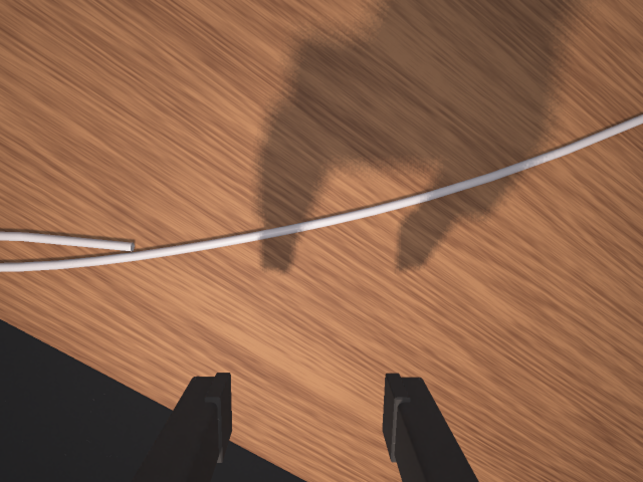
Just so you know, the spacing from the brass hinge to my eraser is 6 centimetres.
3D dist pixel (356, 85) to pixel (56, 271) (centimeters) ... 20
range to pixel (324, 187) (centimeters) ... 21
